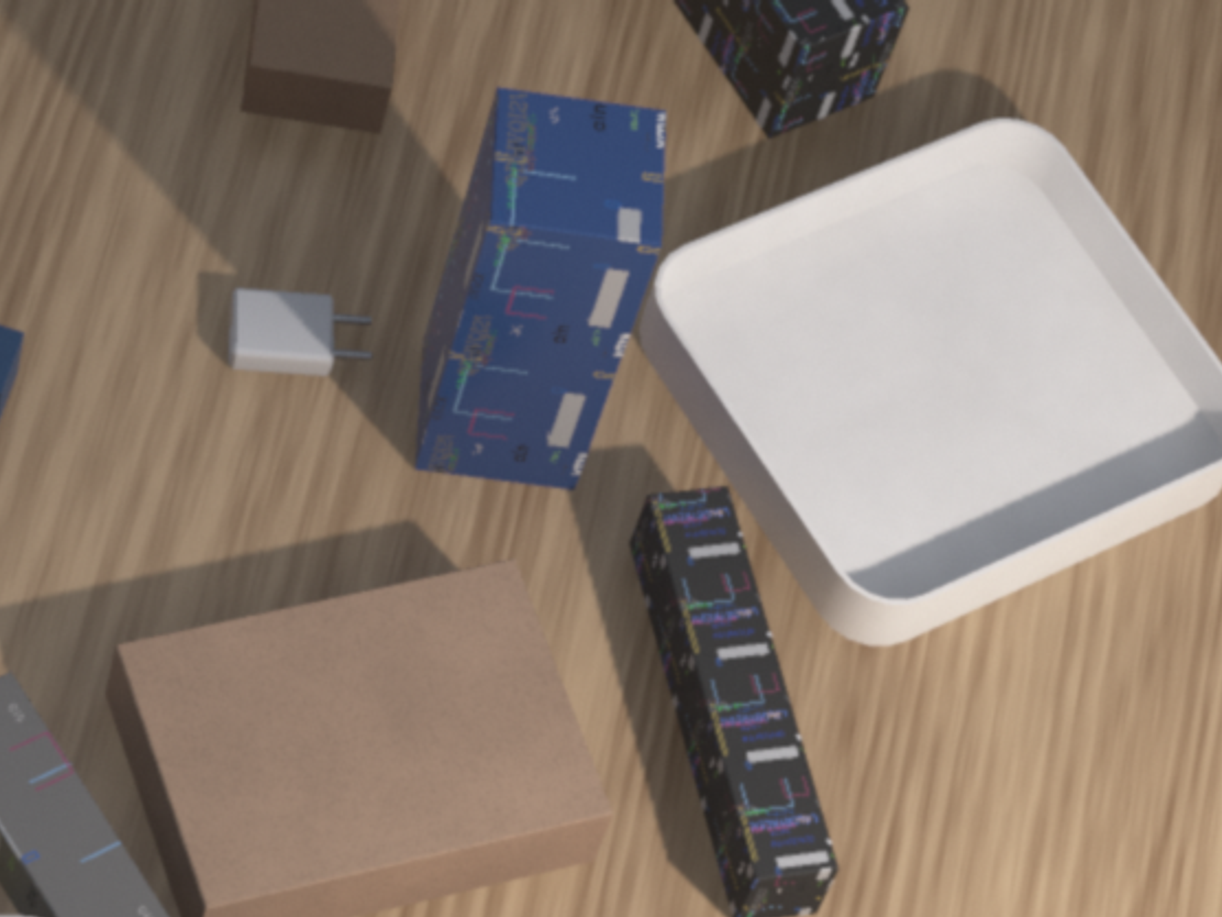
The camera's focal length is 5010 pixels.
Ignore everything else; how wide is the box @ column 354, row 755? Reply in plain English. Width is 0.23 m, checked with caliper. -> 0.23 m wide.
